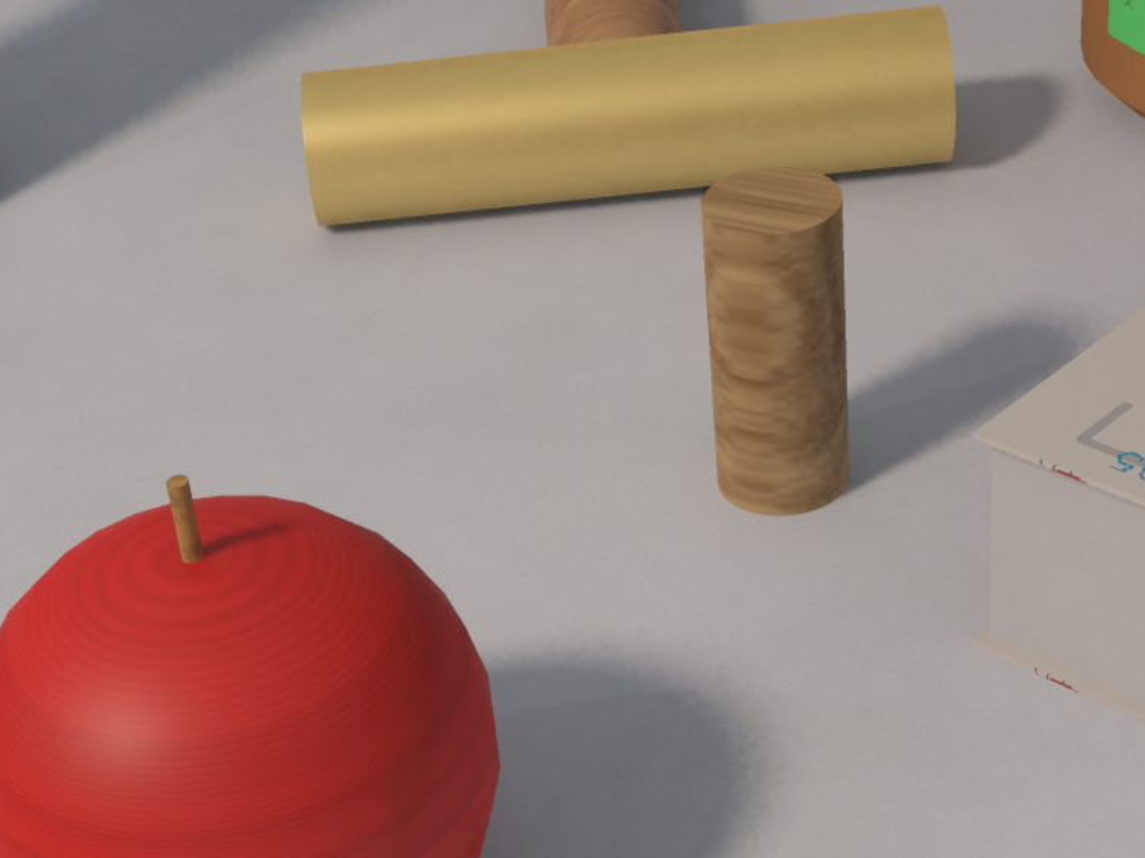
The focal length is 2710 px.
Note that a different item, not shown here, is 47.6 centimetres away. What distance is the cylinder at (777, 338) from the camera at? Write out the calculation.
Actual size ≈ 5.0 cm
Edge pixels: (770, 167), (782, 514)
Apparent size = √((782 − 770)² + (514 − 167)²) = 347 px
Depth = focal length × actual size / apparent size = 2710 × 5.0 / 347 = 39.0 cm
